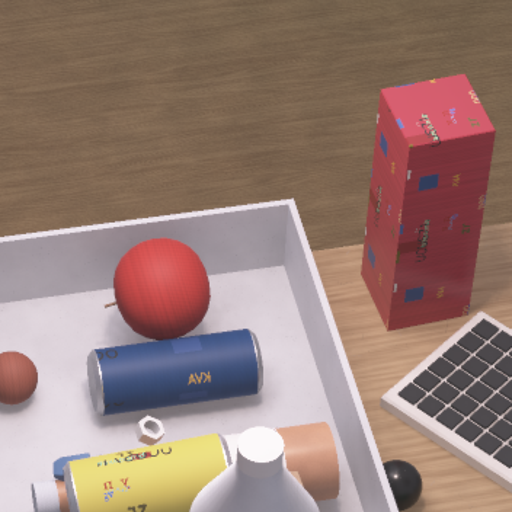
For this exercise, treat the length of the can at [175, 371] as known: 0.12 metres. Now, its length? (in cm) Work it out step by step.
True size = 12.0 cm (given)
There's nothing to calculate: the length is 12.0 cm.
